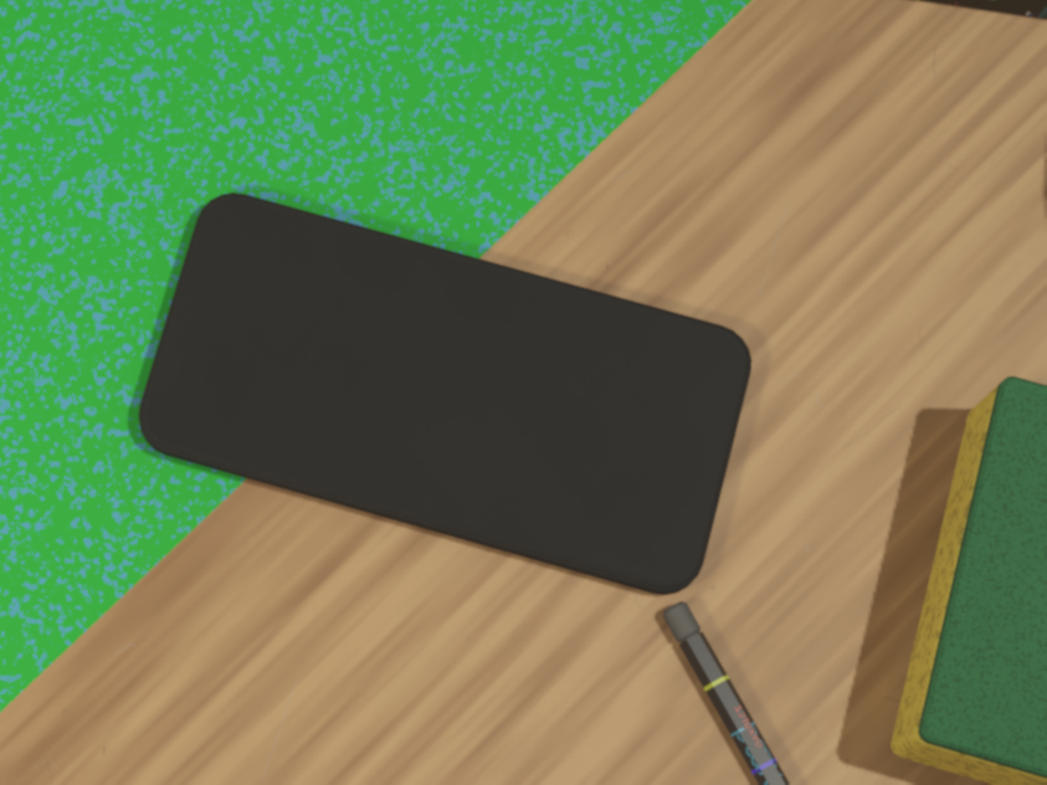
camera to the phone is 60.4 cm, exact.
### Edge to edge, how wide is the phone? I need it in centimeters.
6

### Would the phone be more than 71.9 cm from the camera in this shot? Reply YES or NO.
NO

